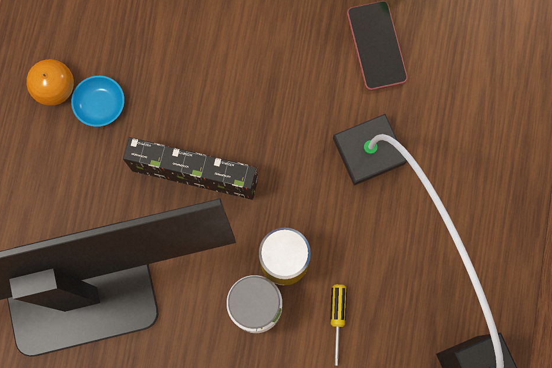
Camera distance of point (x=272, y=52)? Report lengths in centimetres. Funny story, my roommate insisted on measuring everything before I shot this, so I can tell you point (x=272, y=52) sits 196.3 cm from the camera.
196.3 centimetres
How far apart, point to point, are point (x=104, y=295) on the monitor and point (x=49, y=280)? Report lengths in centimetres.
36.4 centimetres
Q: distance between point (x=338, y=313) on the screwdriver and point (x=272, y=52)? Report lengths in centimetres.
58.1 centimetres
